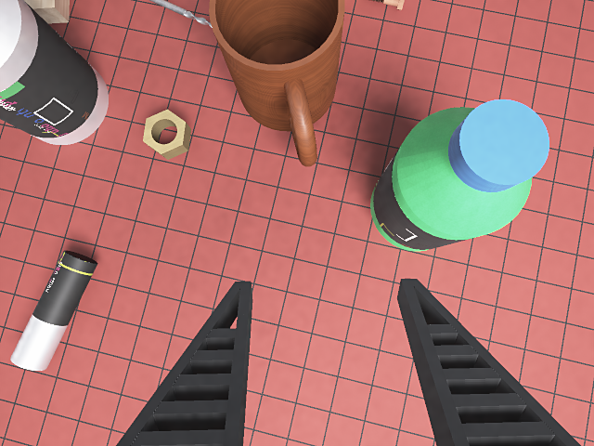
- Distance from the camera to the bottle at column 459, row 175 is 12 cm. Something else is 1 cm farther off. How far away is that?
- It works out to 13 cm.
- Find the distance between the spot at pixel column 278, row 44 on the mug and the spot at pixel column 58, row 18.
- Straight line: 11 cm.
